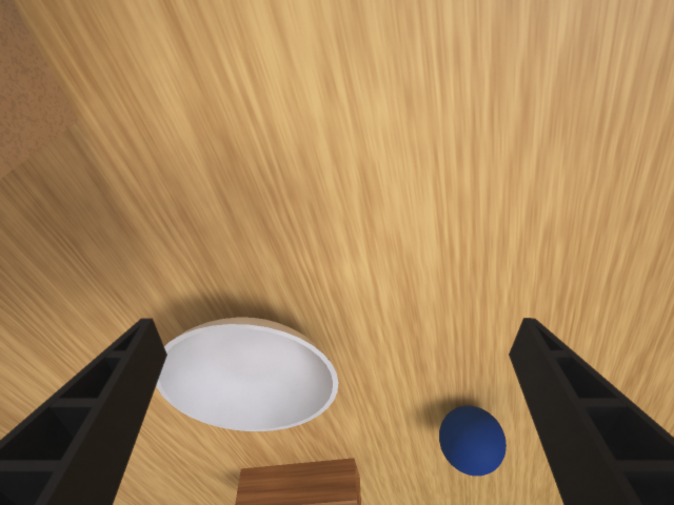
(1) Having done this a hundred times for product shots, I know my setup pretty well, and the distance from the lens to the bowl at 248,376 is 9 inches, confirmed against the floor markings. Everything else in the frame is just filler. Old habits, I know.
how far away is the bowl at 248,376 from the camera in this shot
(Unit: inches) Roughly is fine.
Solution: 9 inches
